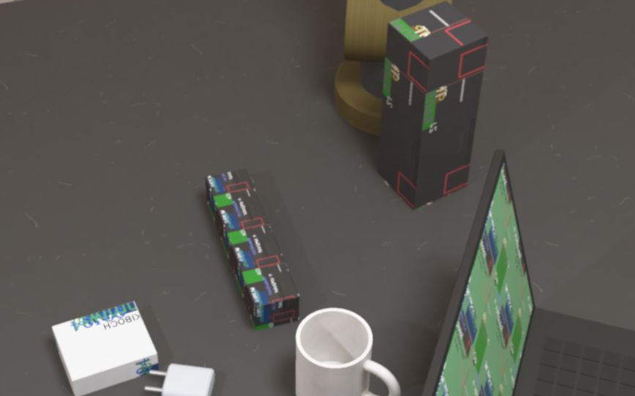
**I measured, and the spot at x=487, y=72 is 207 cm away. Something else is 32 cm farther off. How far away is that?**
239 cm.

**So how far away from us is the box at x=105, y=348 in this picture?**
159 cm.

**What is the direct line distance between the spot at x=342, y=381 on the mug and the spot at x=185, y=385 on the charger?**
21 cm.

